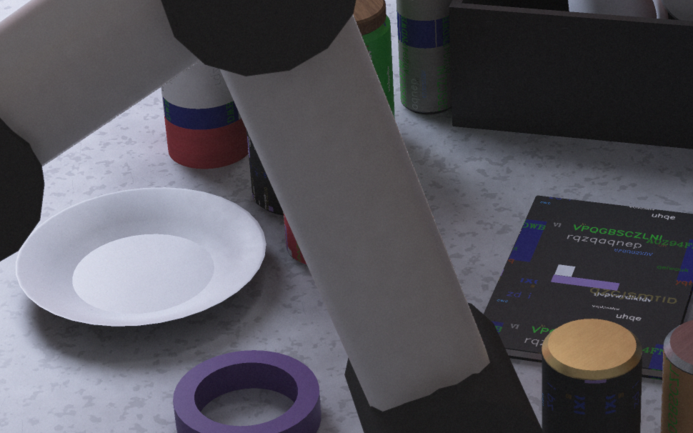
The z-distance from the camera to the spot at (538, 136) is 185.7 centimetres.
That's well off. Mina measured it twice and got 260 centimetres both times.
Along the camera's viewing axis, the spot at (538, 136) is 260 centimetres out.
